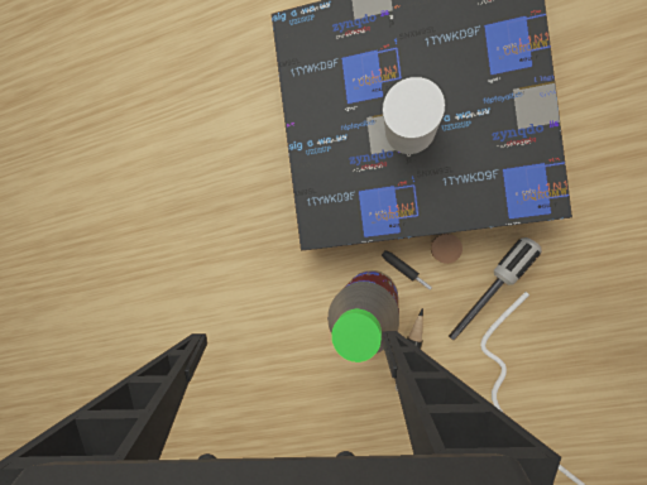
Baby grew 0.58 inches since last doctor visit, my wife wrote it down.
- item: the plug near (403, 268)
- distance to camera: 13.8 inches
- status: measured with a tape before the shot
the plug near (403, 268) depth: 13.8 inches.
